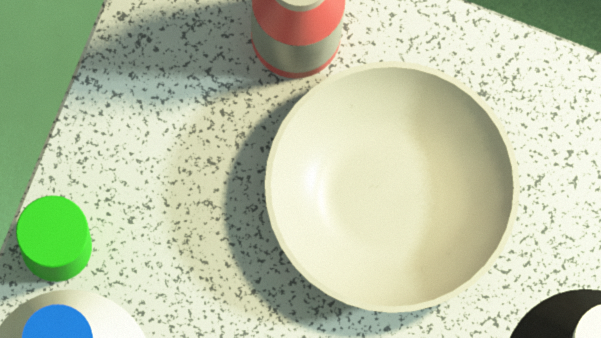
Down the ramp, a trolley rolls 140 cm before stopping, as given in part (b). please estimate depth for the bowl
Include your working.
True span: about 12.5 cm
Edge pixels: (302, 97), (481, 276)
Apparent span = sqrt((481 - 302)^2 + (276 - 97)^2) = 253 px
Focal length: about 3920 px
Depth = focal length * true span / apparent span = 3920 * 12.5 / 253 = 193.7 cm
